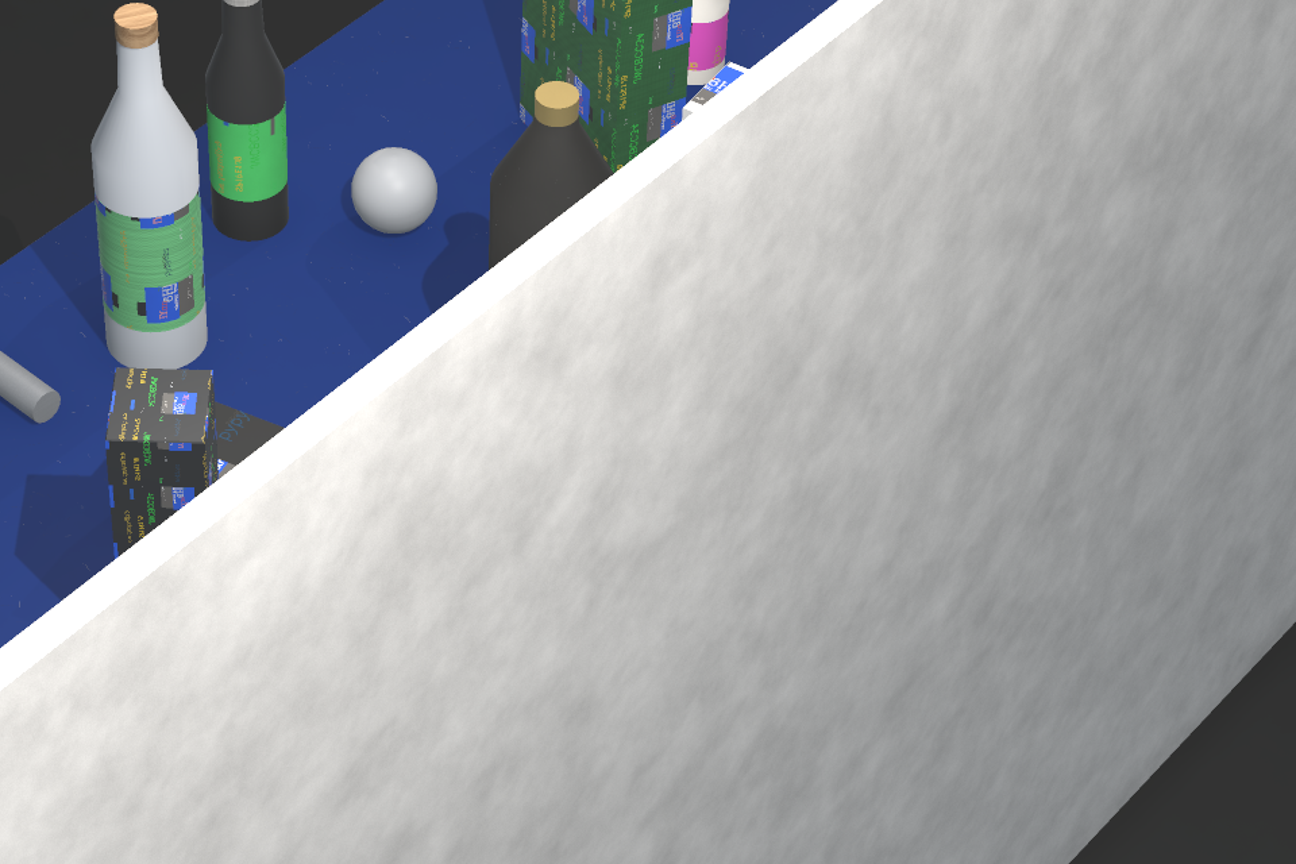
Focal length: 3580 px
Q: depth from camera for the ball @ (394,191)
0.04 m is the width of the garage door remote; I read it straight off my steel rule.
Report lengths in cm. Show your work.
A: Real size ≈ 6.5 cm
Endpoints: (351, 190), (436, 190)
Apparent size = 436 − 351 = 85 px
Depth = focal length × real size / apparent size = 3580 × 6.5 / 85 = 273.8 cm
